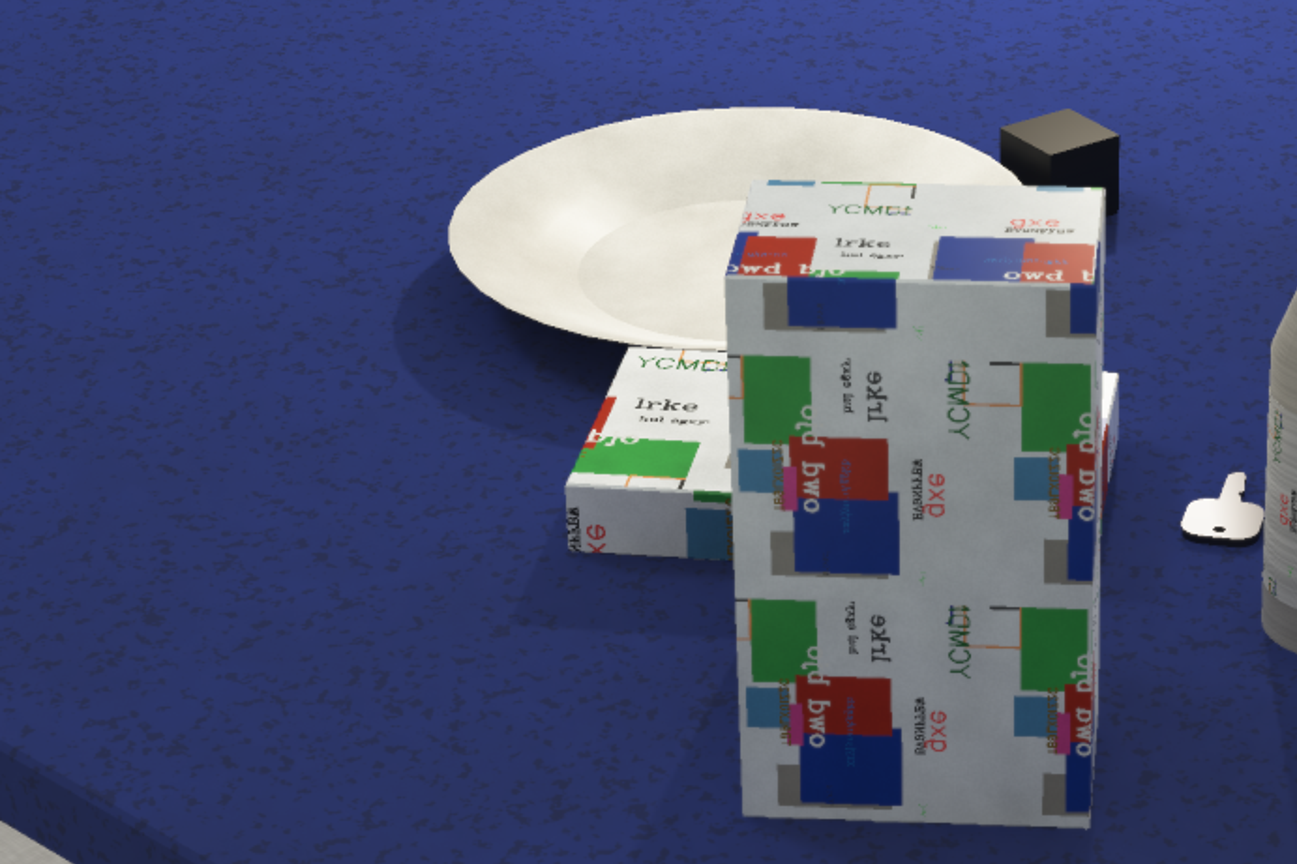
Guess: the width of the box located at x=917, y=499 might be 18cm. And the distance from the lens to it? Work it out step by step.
Real size ≈ 9.8 cm
Edge pixels: (732, 501), (1099, 506)
Apparent size = √((1099 - 732)² + (506 - 501)²) = 367 px
Focal length ≈ 3990 px
Depth = focal length × real size / apparent size = 3990 × 9.8 / 367 = 106.5 cm
